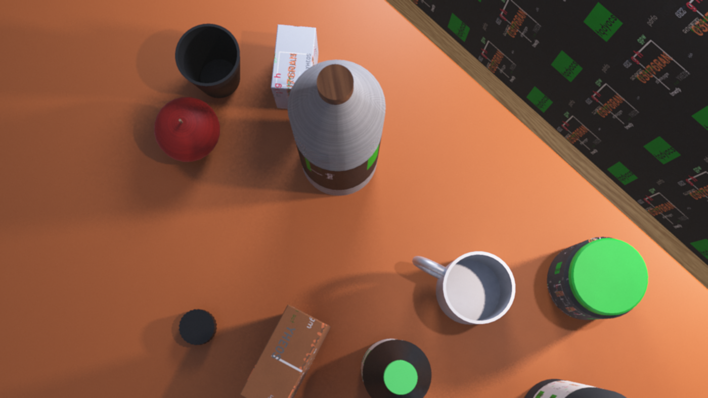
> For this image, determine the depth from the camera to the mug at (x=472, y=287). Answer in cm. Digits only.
98.2
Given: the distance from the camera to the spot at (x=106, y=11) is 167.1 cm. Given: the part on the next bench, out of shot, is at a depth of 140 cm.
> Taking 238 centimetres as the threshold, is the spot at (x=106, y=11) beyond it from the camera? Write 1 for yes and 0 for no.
0
